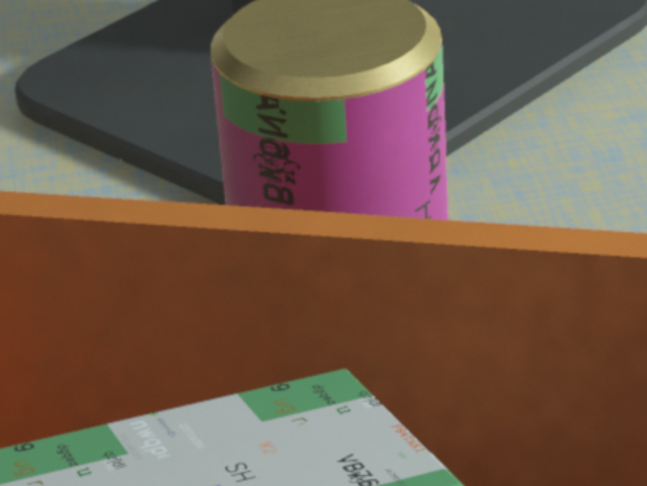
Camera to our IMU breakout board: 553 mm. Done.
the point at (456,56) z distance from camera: 838 mm
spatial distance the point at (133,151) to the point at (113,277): 248 mm
